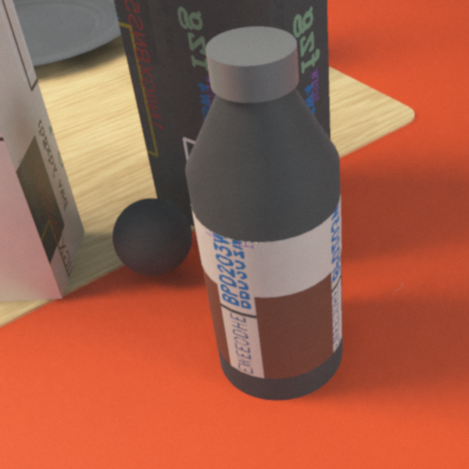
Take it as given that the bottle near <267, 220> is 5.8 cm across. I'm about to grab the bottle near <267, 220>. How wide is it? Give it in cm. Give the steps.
Physical size: about 5.8 cm (your figure)
No estimate is needed, so the answer is 5.8 cm.
